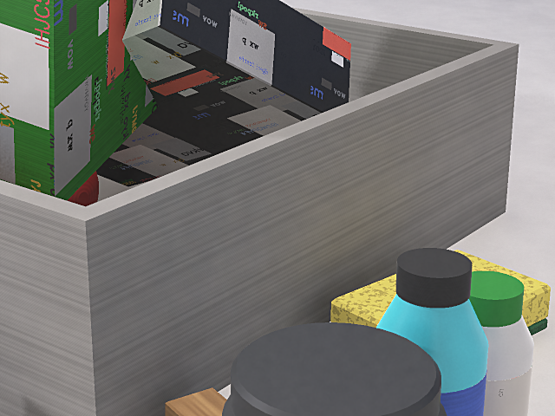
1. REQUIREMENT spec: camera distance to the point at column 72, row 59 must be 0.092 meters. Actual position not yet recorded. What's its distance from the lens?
0.609 meters
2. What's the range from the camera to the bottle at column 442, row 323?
0.477 meters
